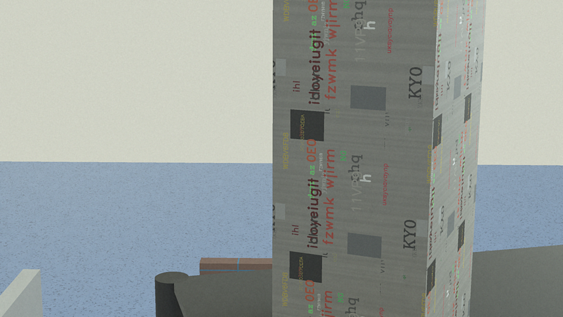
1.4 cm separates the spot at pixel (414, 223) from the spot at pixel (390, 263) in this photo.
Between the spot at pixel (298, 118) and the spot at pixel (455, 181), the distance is 5.6 cm.
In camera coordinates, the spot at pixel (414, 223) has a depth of 24.7 cm.
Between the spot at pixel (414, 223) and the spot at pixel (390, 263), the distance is 1.4 cm.
